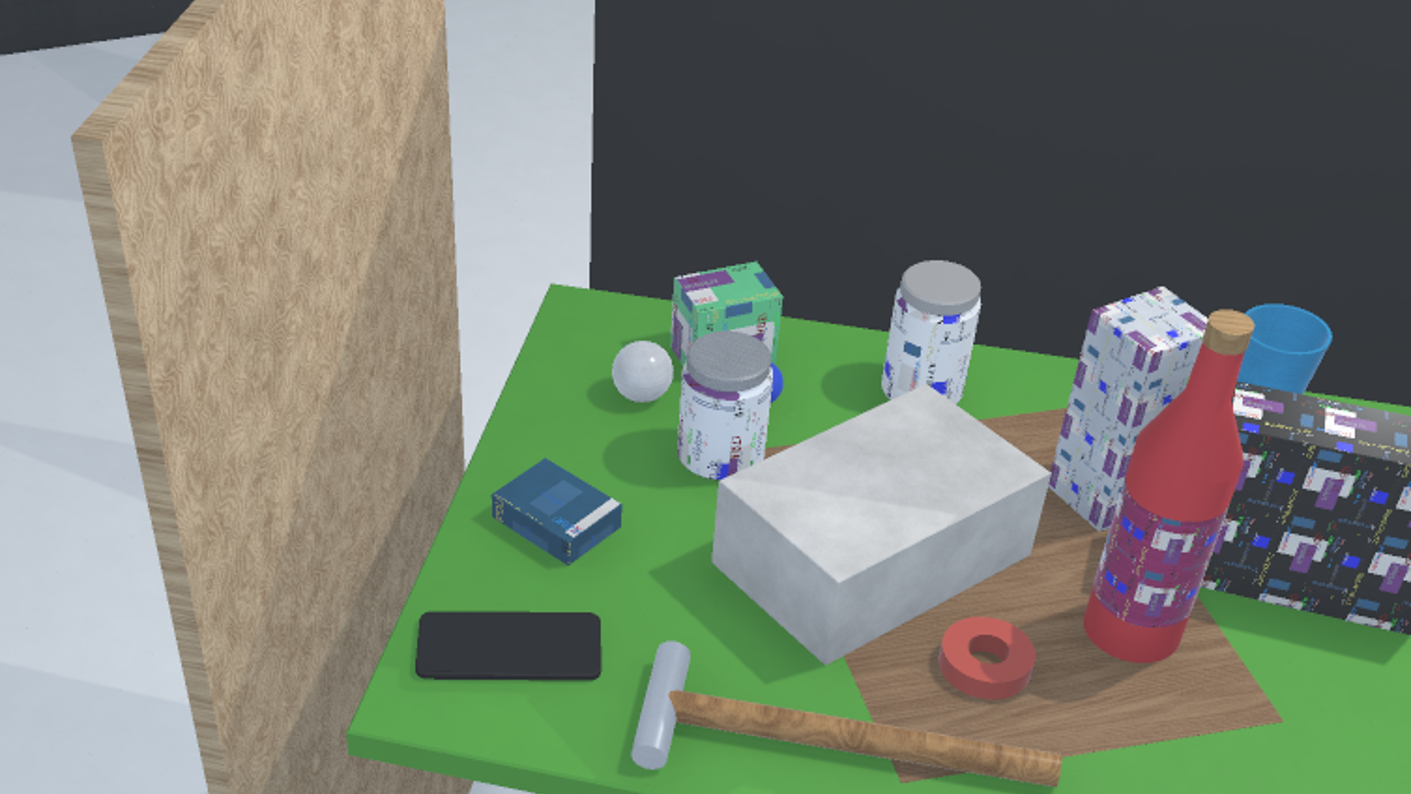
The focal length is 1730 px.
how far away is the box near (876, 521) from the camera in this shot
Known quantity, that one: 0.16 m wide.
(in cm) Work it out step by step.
Actual span = 16.0 cm (your figure)
Edges: (833, 428), (930, 608)
Apparent span = √((930 - 833)² + (608 - 428)²) = 204 px
Distance = focal length · actual span / apparent span = 1730 · 16.0 / 204 = 135.7 cm
